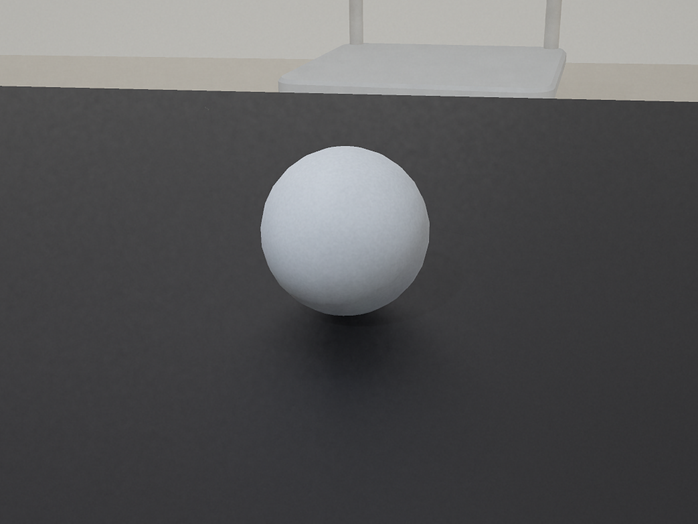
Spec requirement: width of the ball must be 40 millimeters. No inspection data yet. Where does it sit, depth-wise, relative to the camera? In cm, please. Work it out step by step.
Real span ≈ 4.1 cm
Edge pixels: (285, 290), (404, 171)
Apparent span = √((404 − 285)² + (290 − 171)²) = 168 px
Focal length ≈ 850 px
Distance from the camera = focal length × real span ÷ apparent span = 850 × 4.1 ÷ 168 = 20.7 cm
